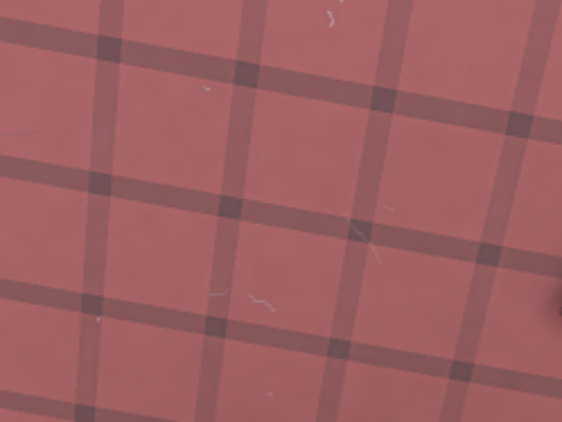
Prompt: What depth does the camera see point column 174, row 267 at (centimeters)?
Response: 29.6

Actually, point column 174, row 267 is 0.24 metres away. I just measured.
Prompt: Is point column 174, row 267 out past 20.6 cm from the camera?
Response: Yes.

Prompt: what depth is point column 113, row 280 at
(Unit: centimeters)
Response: 24.4

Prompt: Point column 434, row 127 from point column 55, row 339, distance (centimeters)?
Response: 12.9

